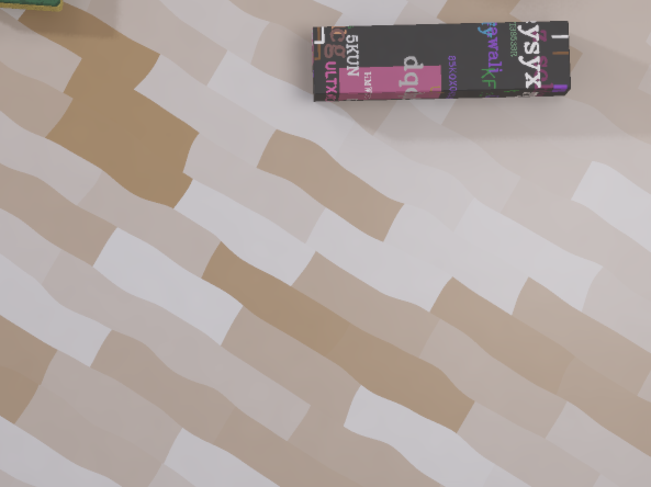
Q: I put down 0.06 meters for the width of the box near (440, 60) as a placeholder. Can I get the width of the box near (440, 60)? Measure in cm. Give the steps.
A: Distance ≈ 167.7 cm
Edge pixels: (440, 24), (442, 98)
Apparent size = √((442 − 440)² + (98 − 24)²) = 74 px
Focal length ≈ 2420 px
Actual size = distance × apparent size ÷ focal length = 167.7 × 74 ÷ 2420 = 5.1 cm
